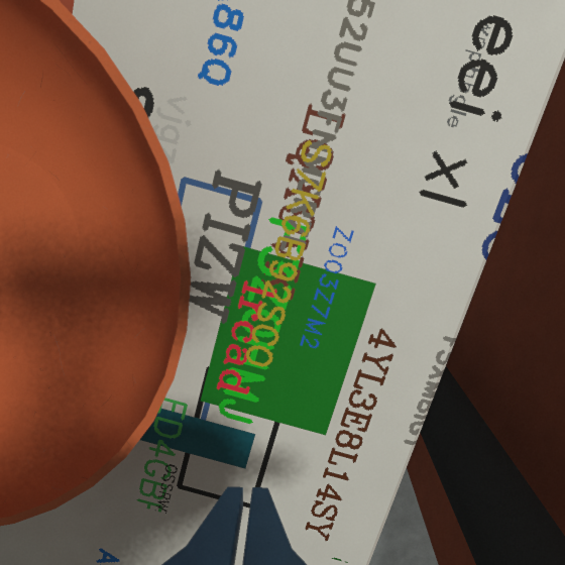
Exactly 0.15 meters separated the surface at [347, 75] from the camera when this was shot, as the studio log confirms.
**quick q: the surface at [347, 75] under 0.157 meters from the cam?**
Yes

